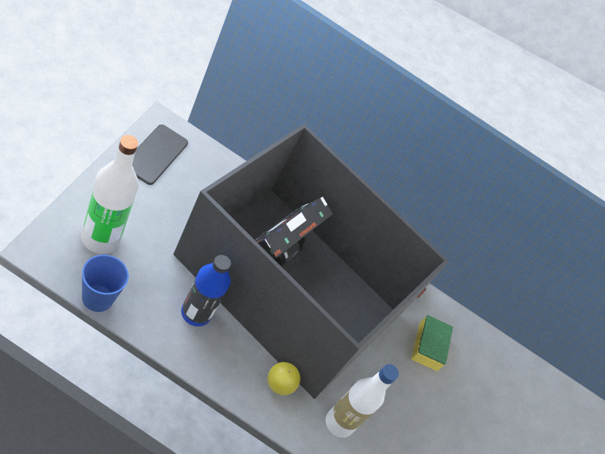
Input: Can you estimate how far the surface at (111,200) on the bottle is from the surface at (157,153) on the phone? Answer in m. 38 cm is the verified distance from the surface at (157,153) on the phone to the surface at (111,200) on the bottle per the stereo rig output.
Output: 0.38 m.
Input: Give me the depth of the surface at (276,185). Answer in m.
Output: 2.15 m.
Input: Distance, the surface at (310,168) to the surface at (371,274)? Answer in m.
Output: 0.3 m.
